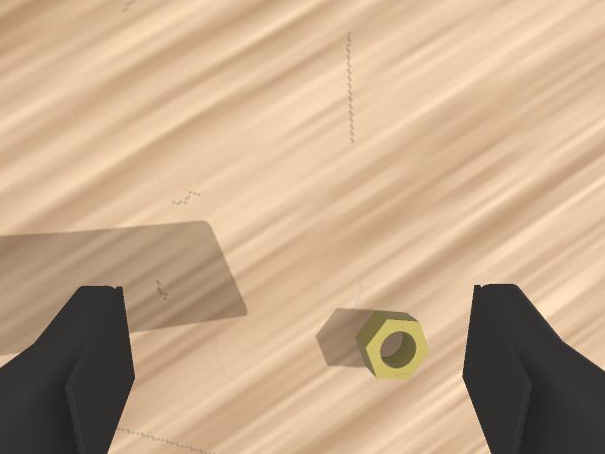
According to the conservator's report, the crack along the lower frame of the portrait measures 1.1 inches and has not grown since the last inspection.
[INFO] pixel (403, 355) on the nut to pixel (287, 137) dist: 2.6 inches.
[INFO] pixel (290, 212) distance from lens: 6.3 inches.
